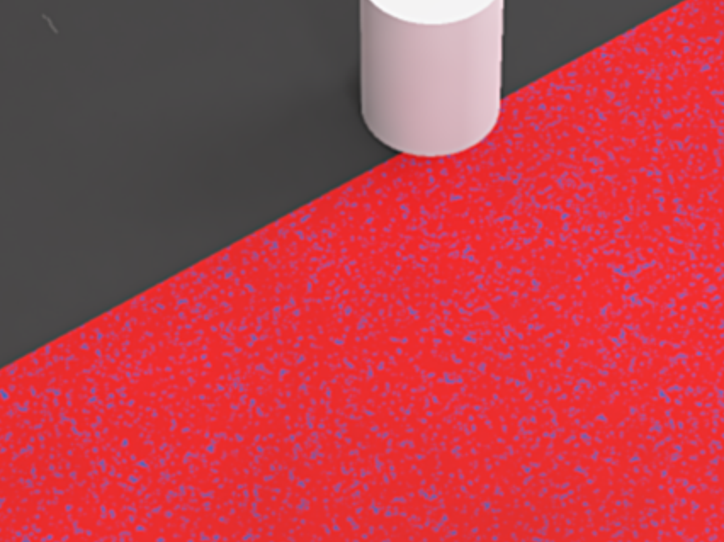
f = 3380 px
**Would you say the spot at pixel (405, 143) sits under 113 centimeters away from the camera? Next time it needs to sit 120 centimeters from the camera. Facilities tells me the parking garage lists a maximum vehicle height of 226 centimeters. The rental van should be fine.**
Yes.

